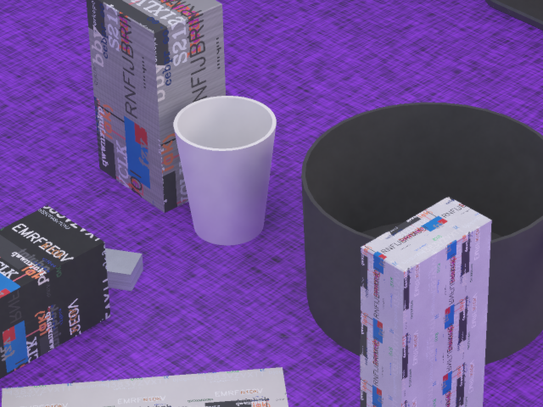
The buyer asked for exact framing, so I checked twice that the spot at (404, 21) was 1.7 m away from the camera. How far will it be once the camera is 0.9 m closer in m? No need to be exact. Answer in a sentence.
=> Going by the figure you gave, it's 0.8 m.
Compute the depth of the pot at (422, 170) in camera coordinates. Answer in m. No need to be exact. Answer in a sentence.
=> In camera coordinates, the pot at (422, 170) has a depth of 1.4 m.
